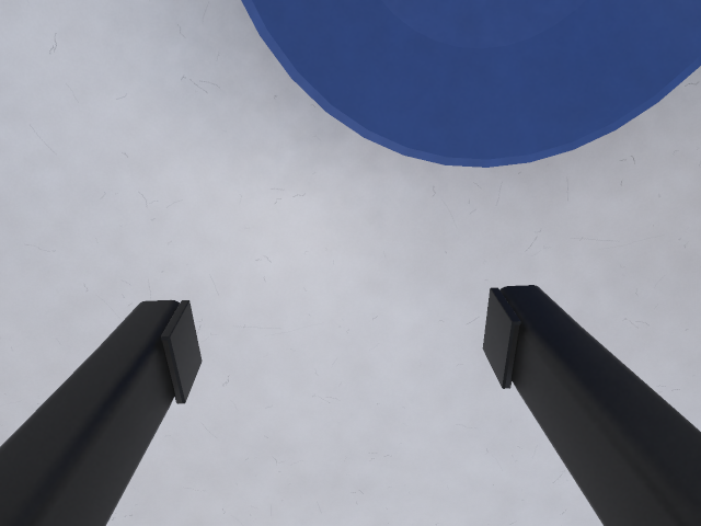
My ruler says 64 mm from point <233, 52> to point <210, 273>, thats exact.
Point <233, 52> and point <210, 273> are 64 mm apart.
